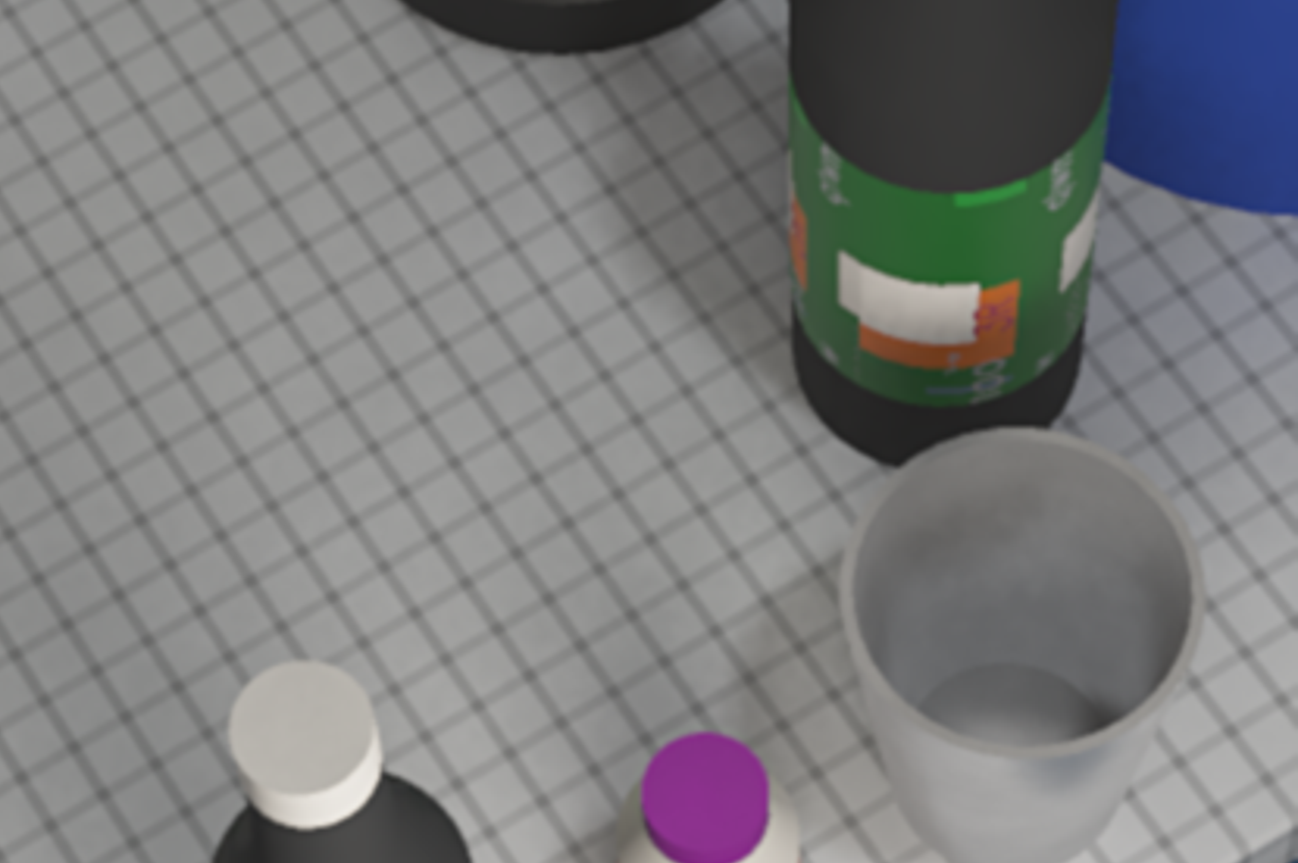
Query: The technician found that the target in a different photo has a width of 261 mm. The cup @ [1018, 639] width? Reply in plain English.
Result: 82 mm or so.
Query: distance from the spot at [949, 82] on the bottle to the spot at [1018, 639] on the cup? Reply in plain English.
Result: Approximately 189 mm.
